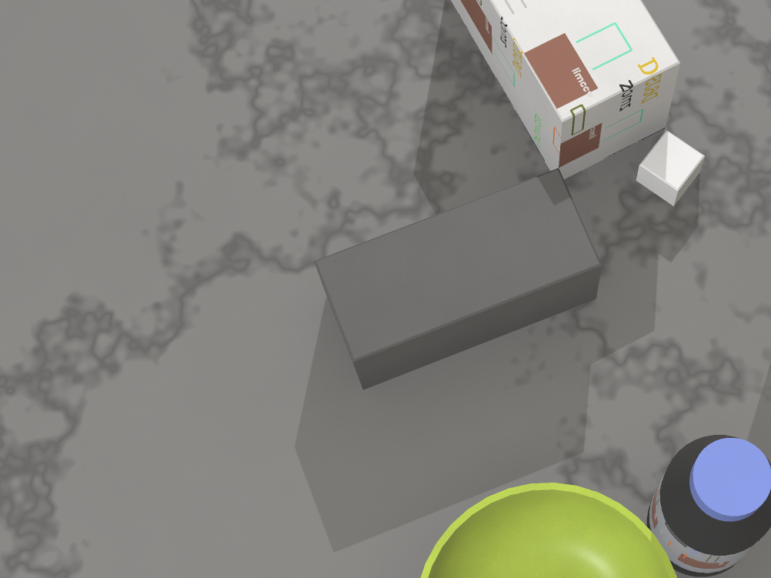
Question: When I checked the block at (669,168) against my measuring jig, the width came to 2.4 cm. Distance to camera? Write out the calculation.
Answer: Physical size = 2.4 cm (from the question)
Endpoints: (648, 153), (691, 183)
Size in the image = sqrt((691 - 648)^2 + (183 - 153)^2) = 52 px
Focal length ≈ 1670 px
Distance = focal length * physical size / size in the image = 1670 * 2.4 / 52 = 77.1 cm
